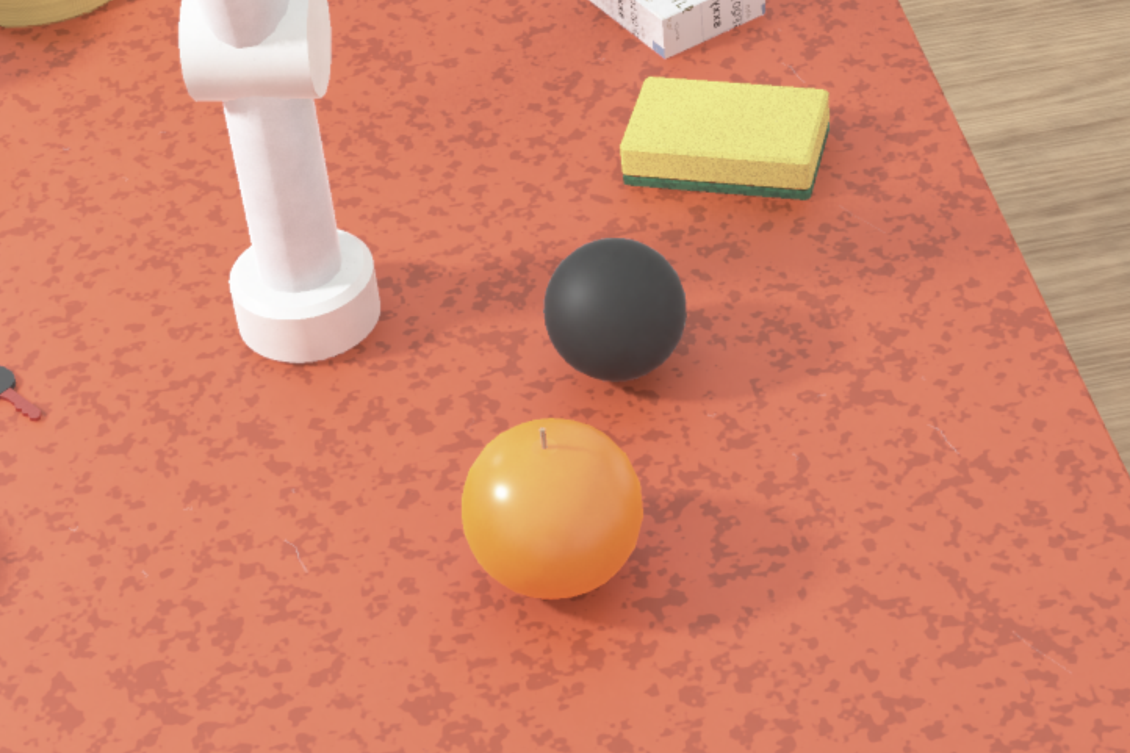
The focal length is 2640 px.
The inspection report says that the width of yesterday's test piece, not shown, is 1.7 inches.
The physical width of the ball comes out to 2.6 inches.
